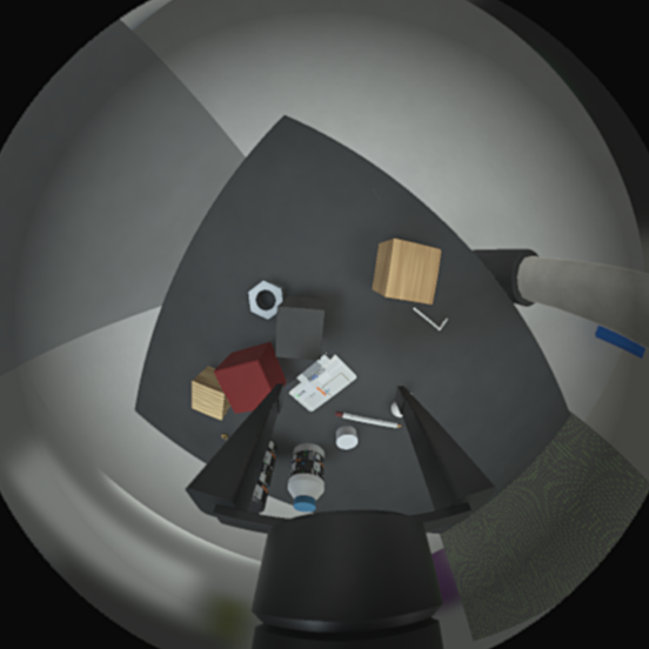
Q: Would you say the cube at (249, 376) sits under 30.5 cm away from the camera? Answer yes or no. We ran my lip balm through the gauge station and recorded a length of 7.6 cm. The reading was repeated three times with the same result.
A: Yes.
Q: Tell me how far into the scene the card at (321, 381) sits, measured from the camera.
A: Around 30 cm.
